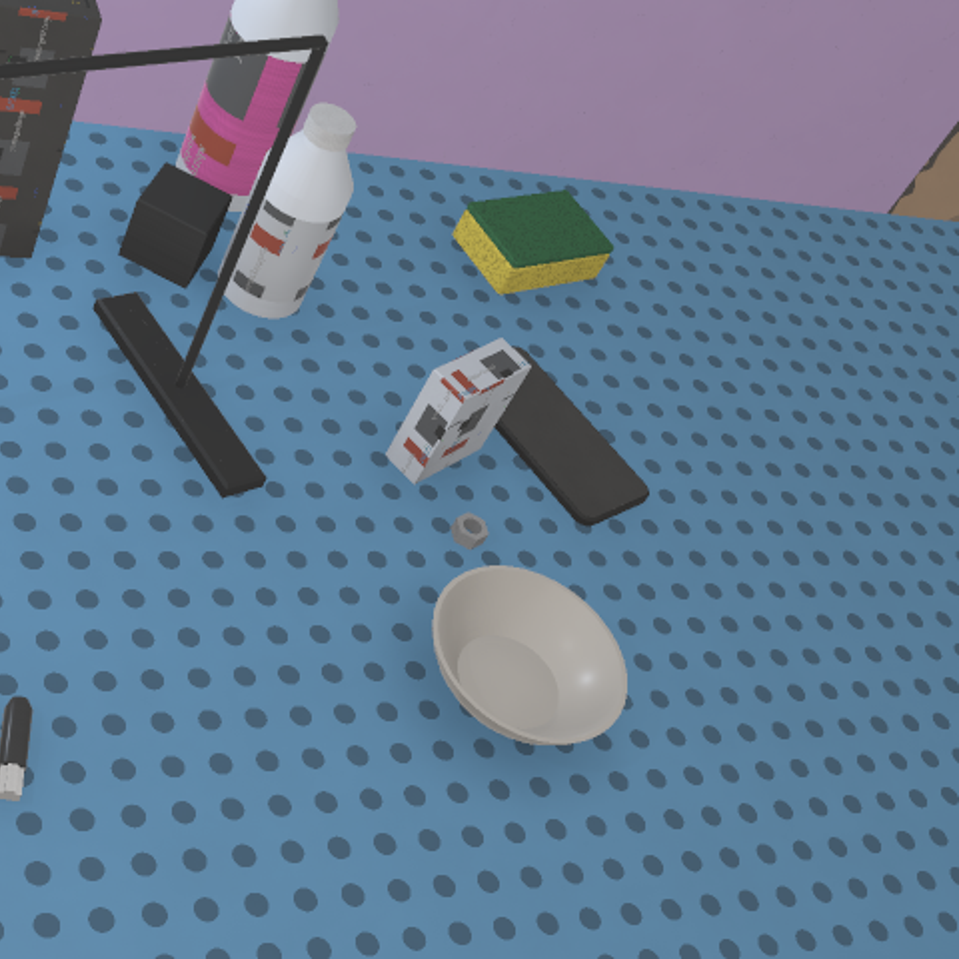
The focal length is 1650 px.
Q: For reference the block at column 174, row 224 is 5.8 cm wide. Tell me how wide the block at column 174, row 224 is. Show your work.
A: True size = 5.8 cm (as stated)
No estimate is needed, so the answer is 5.8 cm.
